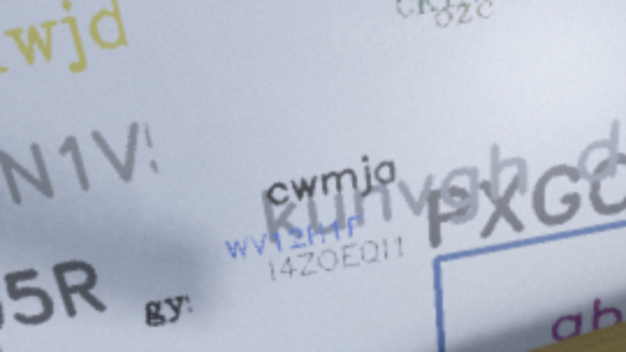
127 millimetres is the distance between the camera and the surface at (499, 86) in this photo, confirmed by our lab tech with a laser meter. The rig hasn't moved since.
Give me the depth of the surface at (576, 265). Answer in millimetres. About 141 millimetres
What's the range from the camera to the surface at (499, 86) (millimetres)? 127 millimetres
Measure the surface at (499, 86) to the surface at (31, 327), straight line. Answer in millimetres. About 96 millimetres
